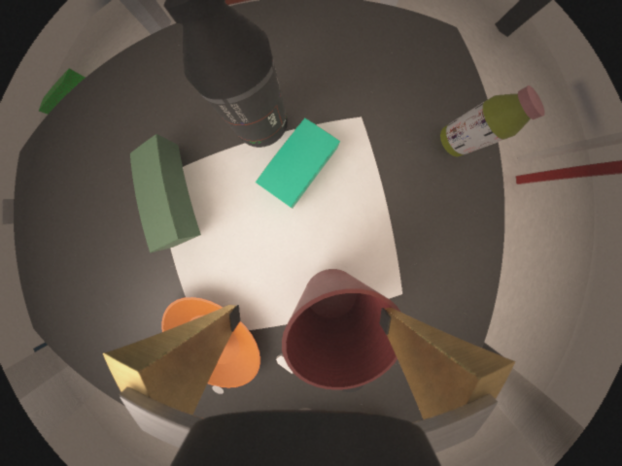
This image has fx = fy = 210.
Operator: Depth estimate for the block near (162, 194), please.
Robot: 17.8 centimetres
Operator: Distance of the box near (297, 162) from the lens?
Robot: 19.9 centimetres
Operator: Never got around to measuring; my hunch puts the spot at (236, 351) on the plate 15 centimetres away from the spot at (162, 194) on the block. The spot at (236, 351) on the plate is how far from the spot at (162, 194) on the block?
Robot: 21.6 centimetres
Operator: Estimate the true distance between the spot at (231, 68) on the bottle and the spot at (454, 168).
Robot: 27.6 centimetres
